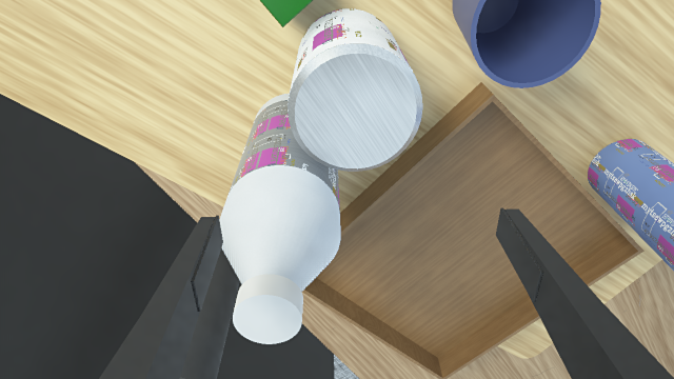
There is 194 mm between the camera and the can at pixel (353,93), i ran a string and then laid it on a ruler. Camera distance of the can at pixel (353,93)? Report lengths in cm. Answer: According to the information above, 19.4 centimetres.
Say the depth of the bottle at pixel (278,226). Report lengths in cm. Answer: Depth: 17.8 centimetres.
